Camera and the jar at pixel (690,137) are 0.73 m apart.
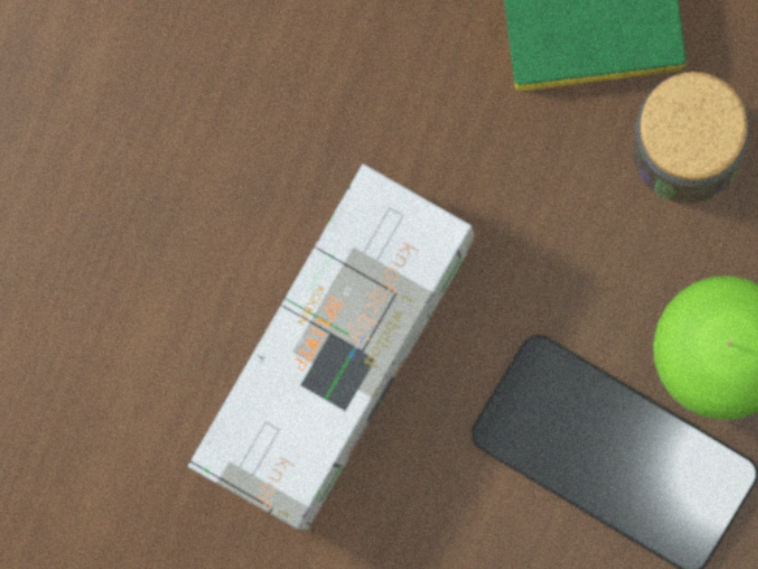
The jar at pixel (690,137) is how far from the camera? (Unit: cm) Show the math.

Depth = 73.0 cm (from the question)
Answer: 73.0 cm
